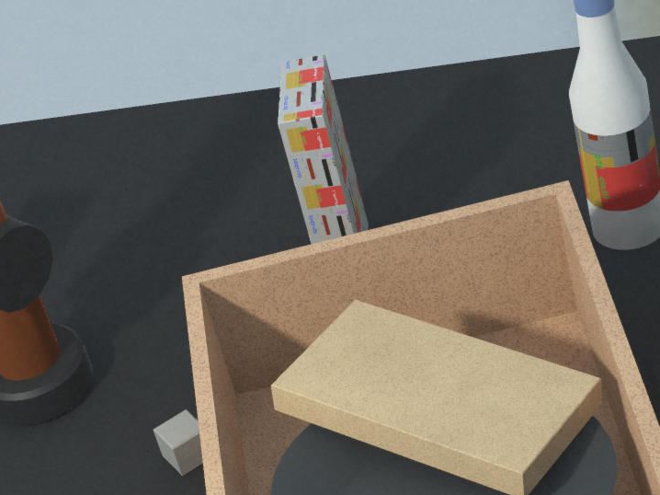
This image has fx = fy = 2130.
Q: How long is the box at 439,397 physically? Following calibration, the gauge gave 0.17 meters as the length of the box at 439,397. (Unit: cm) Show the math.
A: True size ≈ 17.0 cm (from the question)
There's nothing to calculate: the length is 17.0 cm.
